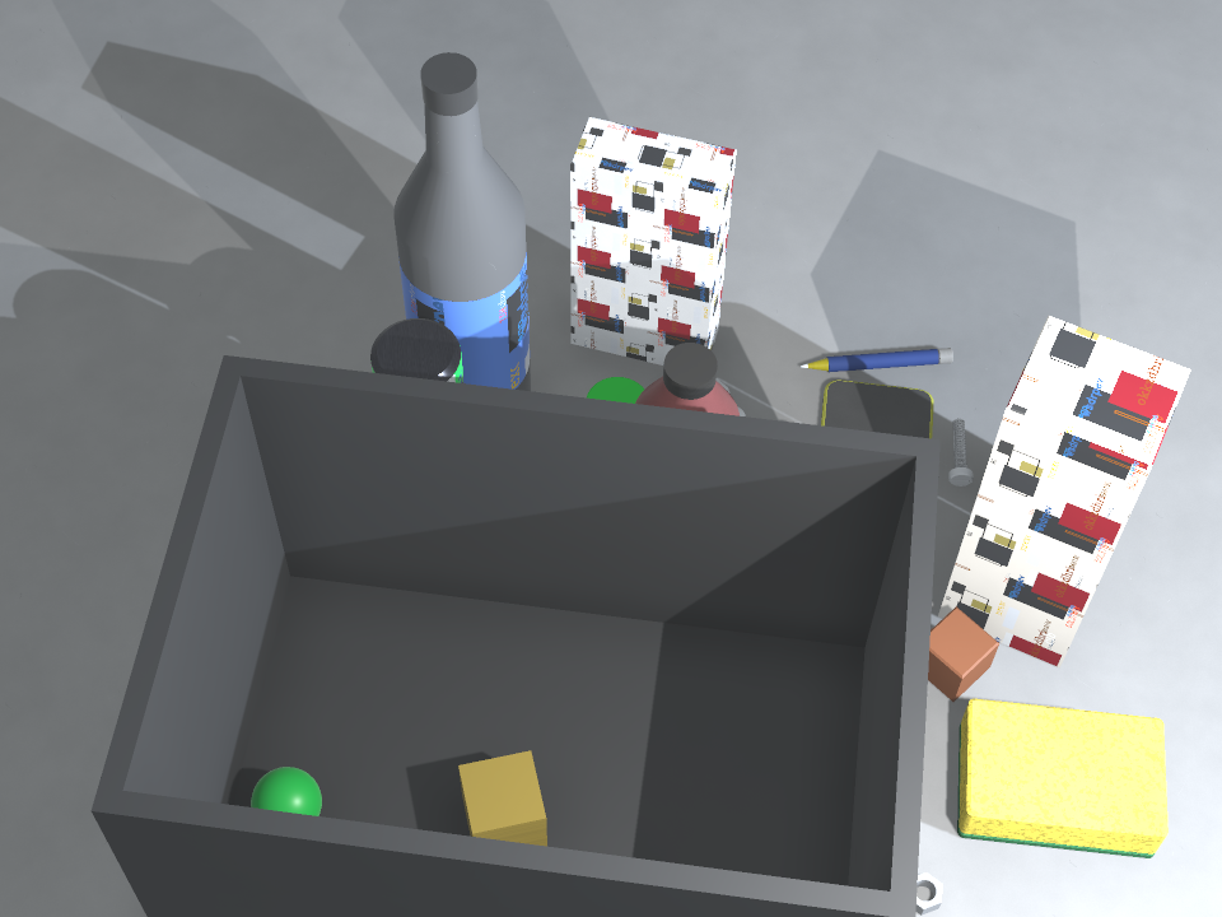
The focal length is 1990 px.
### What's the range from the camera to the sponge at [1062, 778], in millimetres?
approx. 1132 millimeters

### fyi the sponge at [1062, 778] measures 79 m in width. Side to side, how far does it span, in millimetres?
I think there's been a mix-up: it looks like 79 millimeters, not 79 m.

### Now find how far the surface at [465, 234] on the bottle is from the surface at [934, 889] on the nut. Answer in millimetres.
approx. 455 millimeters

